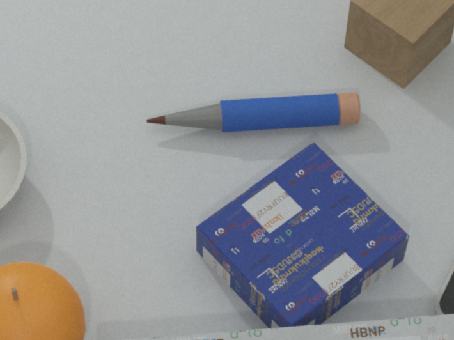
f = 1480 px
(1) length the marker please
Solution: Around 11.9 centimeters long.
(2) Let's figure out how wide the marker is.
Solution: Something like 1.7 centimeters.
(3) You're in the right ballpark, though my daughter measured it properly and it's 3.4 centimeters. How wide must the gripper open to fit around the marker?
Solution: Using the given value, 3.4 centimeters.
